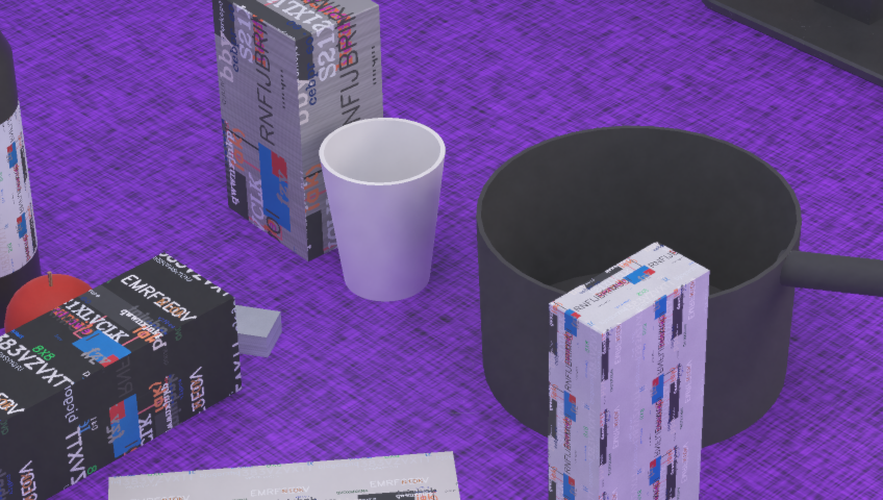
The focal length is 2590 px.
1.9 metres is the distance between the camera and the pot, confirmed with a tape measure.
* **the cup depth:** 1.85 metres
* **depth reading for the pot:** 1.9 metres
